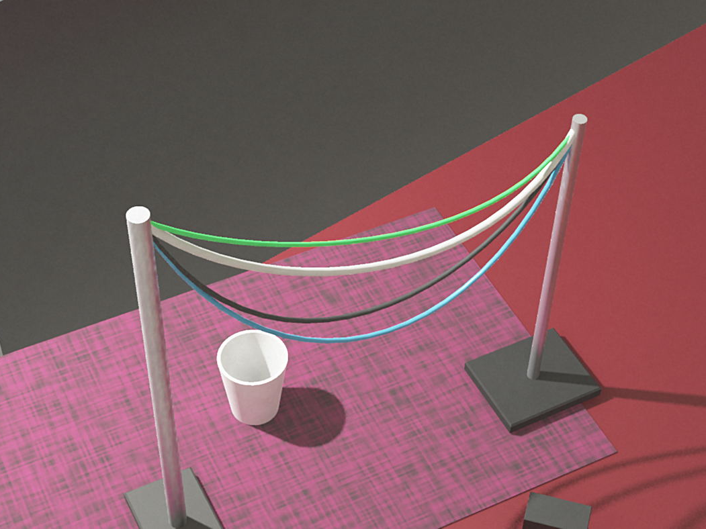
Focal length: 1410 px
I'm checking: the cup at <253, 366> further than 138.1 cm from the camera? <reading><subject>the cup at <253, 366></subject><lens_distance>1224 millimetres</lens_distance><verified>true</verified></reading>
no
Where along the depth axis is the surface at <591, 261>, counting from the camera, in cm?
roughly 135.6 cm
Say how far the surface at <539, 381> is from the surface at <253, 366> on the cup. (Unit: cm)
roughly 25 cm
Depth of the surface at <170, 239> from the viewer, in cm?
roughly 90.4 cm
